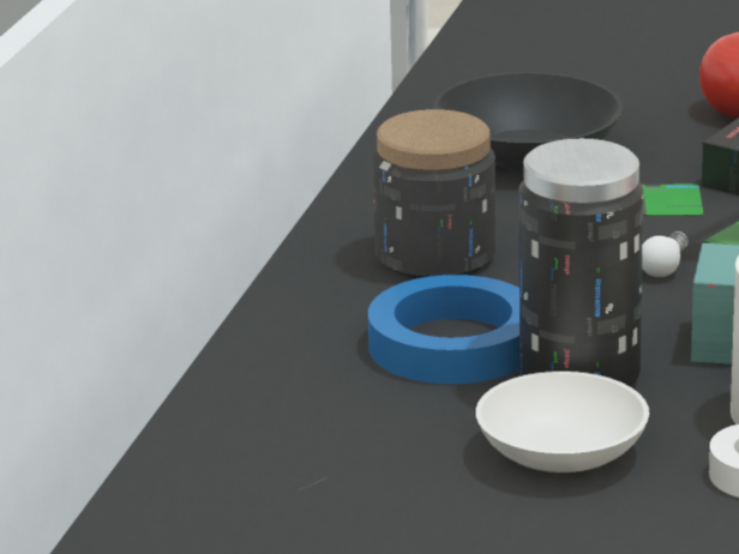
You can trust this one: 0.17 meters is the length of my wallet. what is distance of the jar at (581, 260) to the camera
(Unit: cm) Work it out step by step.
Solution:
Real span ≈ 14.3 cm
Endpoints: (578, 372), (582, 140)
Span in pixels = √((582 - 578)² + (372 - 140)²) = 232 px
Focal length ≈ 2790 px
Distance = focal length · real span / span in pixels = 2790 · 14.3 / 232 = 172.0 cm
